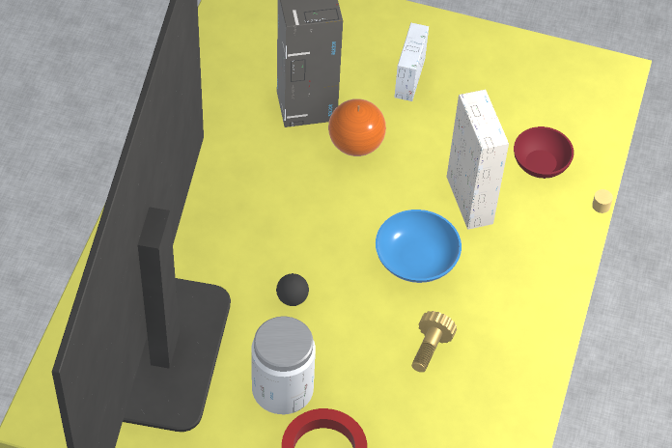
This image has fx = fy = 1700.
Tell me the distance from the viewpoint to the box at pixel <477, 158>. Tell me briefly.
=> 2.19 m or so.
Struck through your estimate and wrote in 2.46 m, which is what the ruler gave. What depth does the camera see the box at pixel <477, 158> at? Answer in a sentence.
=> I'll go with the given 2.46 m.
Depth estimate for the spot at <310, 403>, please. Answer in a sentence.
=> The camera is 2.41 m from the spot at <310, 403>.
